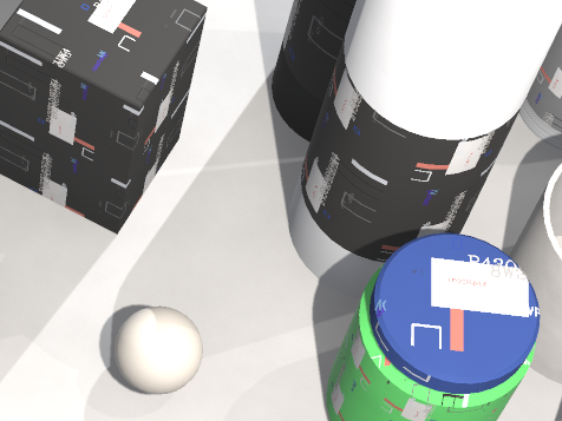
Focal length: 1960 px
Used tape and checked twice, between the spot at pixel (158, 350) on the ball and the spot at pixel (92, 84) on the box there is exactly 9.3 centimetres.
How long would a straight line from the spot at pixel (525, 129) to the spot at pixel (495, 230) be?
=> It comes to 5 centimetres.
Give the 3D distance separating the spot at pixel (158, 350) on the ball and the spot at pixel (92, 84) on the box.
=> You said it's 9.3 centimetres.
